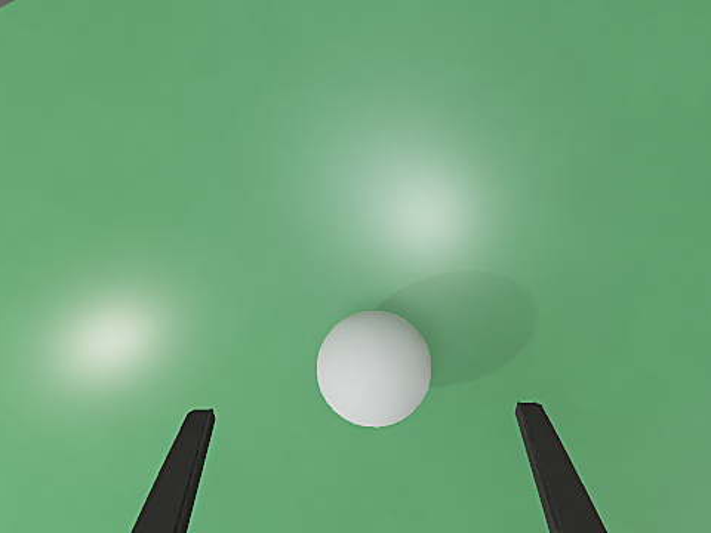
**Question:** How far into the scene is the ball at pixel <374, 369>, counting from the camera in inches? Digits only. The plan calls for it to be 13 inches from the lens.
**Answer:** 11.4

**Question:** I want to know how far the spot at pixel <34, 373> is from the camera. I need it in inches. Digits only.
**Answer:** 15.7

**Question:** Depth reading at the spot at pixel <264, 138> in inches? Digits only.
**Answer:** 13.4

